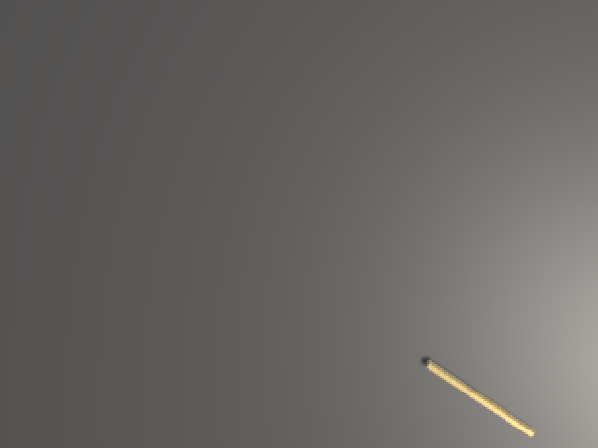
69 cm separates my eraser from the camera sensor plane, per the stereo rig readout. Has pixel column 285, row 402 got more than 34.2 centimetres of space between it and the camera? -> No.
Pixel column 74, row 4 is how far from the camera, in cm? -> 22.6
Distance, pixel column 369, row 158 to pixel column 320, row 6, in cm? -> 5.4
